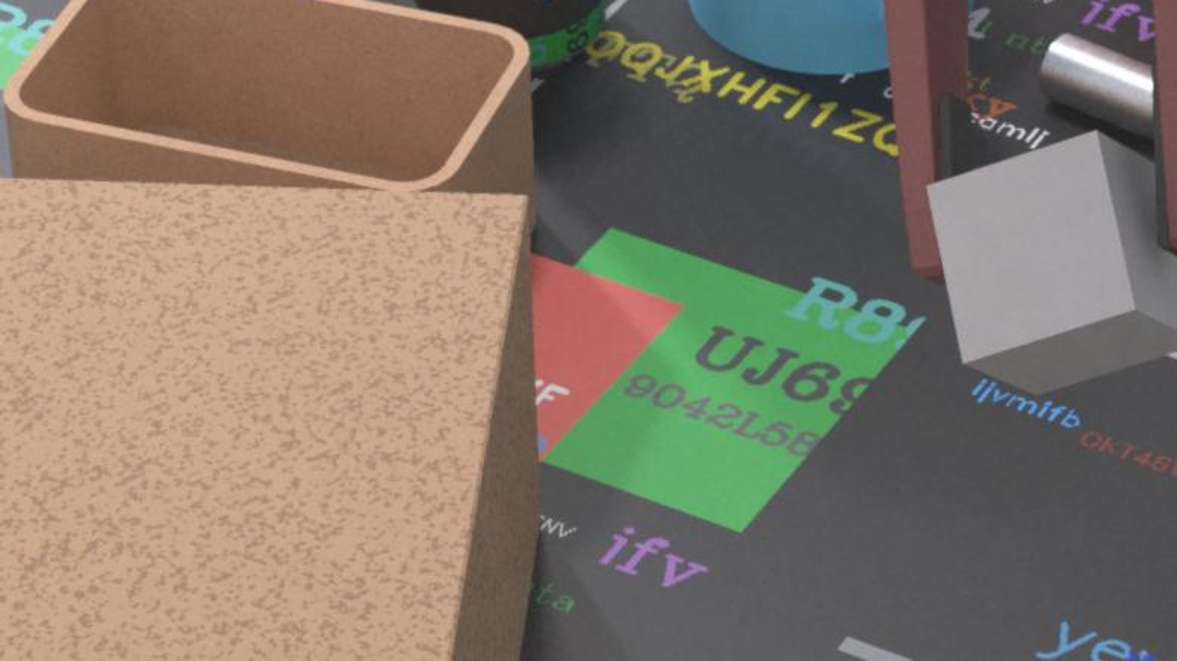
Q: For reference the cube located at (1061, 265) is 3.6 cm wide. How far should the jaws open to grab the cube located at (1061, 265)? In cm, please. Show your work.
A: Actual size = 3.6 cm (from the question)
No estimate is needed, so the answer is 3.6 cm.
